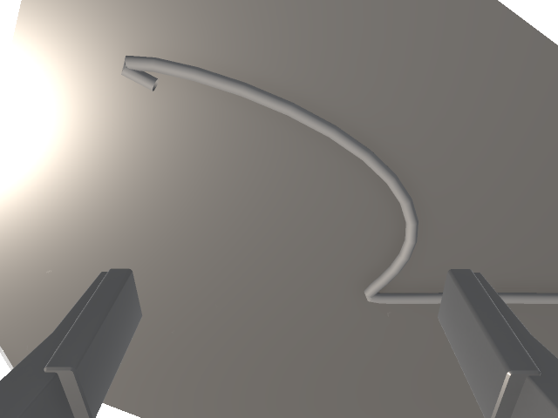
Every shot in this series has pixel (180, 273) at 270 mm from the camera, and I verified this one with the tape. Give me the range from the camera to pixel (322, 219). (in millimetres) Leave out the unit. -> 244
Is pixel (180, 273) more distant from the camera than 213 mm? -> Yes.
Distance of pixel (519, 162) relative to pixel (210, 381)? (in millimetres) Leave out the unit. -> 268
